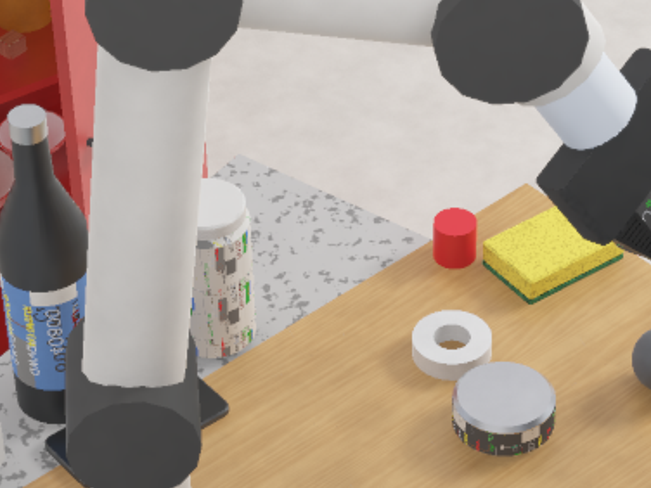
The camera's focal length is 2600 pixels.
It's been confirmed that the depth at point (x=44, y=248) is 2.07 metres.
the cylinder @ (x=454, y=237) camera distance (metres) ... 2.31
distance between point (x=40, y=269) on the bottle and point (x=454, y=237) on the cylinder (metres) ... 0.41
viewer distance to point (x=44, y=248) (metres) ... 2.07
